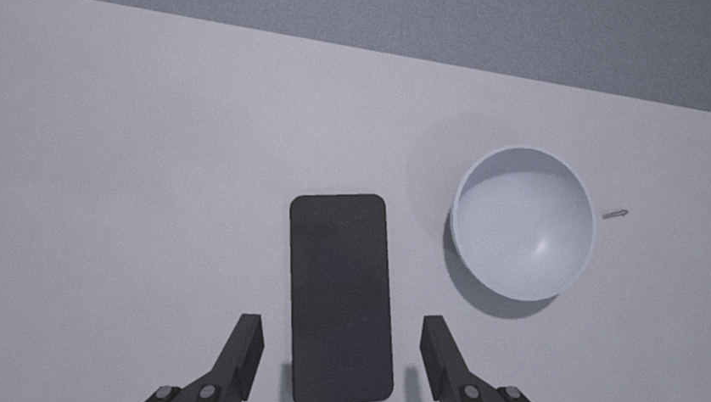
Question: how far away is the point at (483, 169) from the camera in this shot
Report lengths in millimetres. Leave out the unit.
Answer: 241

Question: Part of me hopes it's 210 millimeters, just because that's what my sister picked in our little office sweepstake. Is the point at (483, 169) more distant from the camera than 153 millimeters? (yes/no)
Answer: yes

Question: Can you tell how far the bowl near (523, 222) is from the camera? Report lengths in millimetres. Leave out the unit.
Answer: 255

